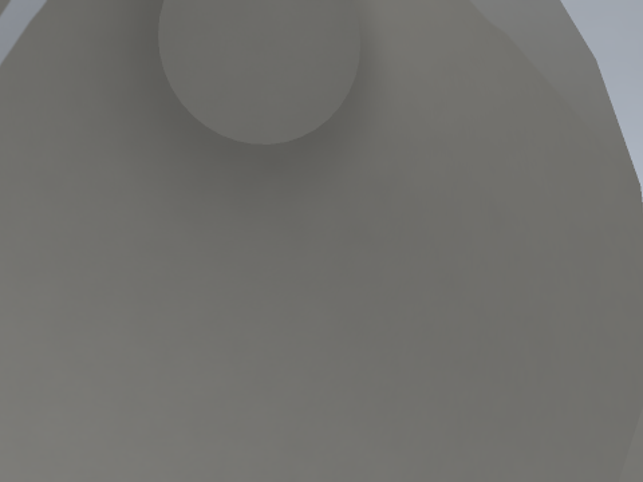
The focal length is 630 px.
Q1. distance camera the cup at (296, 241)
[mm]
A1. 98

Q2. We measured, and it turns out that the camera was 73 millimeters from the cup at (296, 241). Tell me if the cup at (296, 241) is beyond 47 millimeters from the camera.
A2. Yep

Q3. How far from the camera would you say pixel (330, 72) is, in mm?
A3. 96

